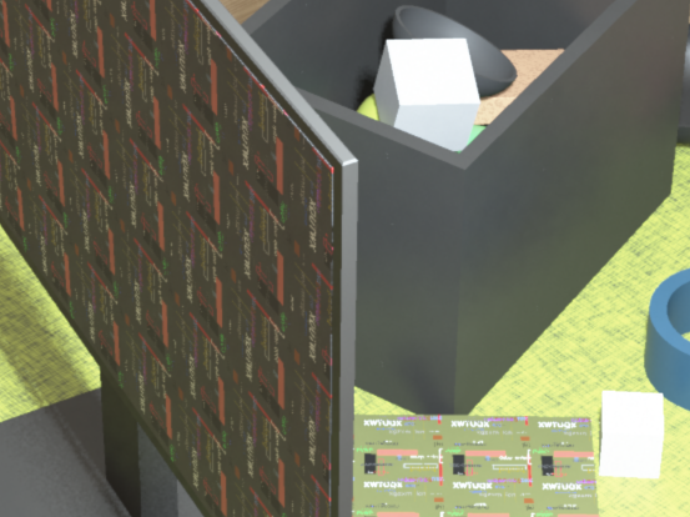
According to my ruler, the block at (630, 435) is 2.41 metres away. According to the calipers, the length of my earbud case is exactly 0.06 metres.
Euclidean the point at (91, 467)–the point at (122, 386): 0.2 metres
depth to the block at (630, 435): 2.41 metres
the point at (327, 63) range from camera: 2.57 metres
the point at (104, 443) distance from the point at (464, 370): 0.31 metres
